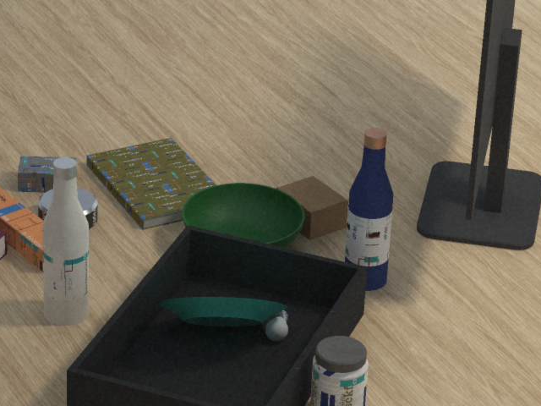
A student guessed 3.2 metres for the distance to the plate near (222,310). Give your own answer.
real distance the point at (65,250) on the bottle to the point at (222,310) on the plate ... 0.2 metres
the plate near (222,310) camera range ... 2.8 metres
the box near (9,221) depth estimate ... 3.1 metres
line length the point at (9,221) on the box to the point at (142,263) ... 0.2 metres
